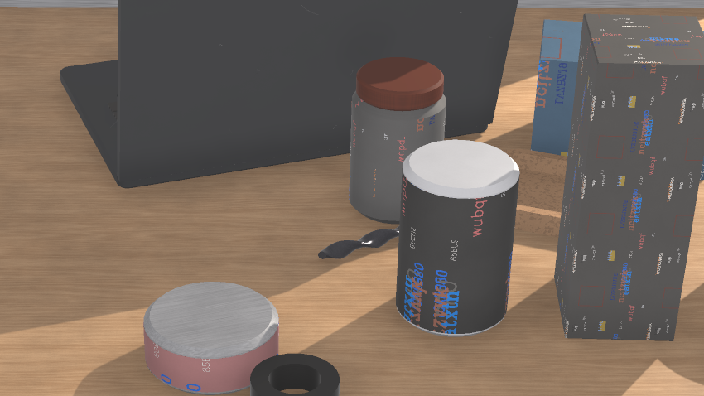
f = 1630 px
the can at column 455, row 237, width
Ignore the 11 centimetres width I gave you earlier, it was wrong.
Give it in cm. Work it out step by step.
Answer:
Depth ≈ 104.1 cm
Edge pixels: (399, 233), (512, 243)
Size in the image = √((512 - 399)² + (243 - 233)²) = 113 px
Physical size = depth × size in the image / focal length = 104.1 × 113 / 1630 = 7.2 cm
